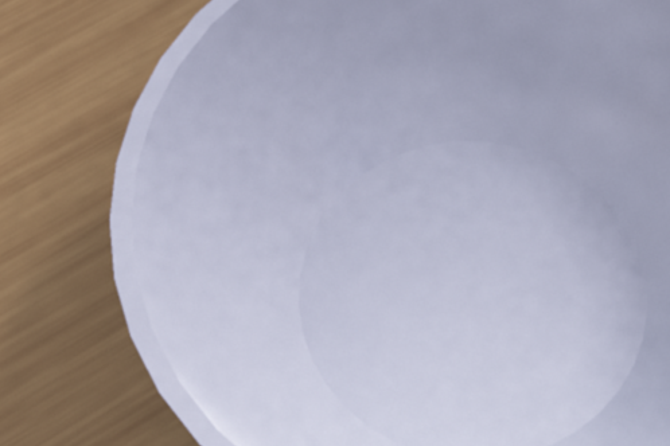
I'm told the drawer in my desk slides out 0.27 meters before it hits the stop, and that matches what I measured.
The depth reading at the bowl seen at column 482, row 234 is 0.271 meters.
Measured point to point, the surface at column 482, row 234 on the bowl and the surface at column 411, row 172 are 0.016 meters apart.
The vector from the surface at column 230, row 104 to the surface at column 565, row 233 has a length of 0.059 meters.
